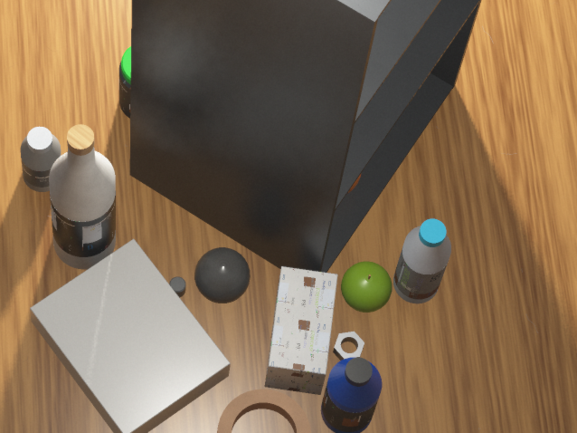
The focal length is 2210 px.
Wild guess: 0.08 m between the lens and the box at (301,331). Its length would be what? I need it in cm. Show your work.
Distance from the camera ~ 258.8 cm
Edge pixels: (293, 390), (309, 270)
Span in pixels = sqrt((309 - 293)**2 + (390 - 270)**2) = 121 px
Real span = distance from the camera * span in pixels / focal length = 258.8 * 121 / 2210 = 14.2 cm
